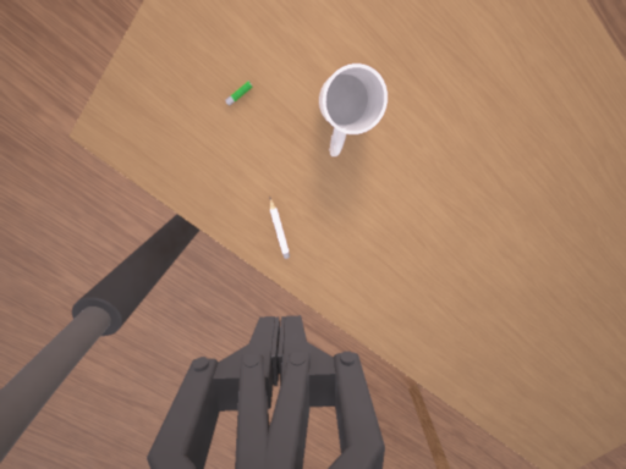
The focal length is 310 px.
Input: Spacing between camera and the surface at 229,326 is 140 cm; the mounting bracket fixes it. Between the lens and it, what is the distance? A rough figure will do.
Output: 140 cm.
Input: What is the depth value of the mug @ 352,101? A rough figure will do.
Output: About 47 cm.
